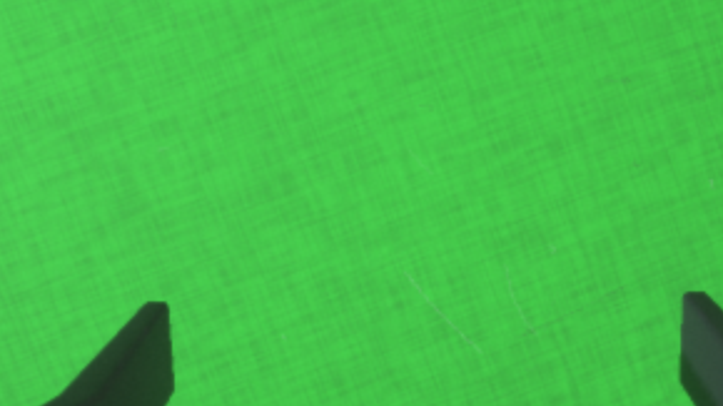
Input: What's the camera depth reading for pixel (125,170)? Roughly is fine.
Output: That's 28 cm.
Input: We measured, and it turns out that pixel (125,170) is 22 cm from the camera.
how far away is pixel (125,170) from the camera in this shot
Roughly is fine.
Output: 22 cm from the camera.
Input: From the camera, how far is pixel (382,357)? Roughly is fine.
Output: The depth is 23 cm.
